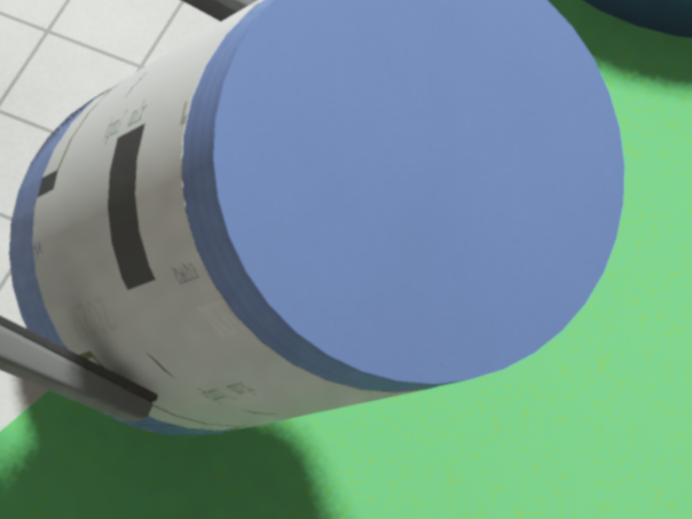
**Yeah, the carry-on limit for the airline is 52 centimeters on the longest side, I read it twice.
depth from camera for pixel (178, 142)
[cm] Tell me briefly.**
Depth: 47.1 centimeters.

